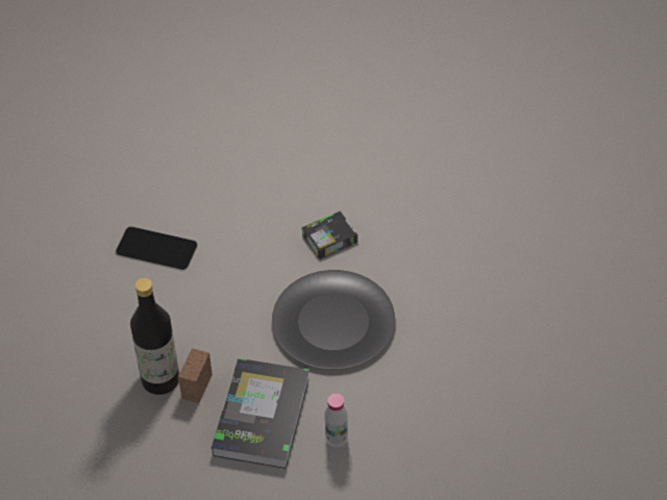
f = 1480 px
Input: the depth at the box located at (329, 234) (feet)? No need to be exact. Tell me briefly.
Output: Around 10 ft.
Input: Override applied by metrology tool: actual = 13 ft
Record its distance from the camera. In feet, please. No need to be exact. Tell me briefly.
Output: The depth is 13 ft.
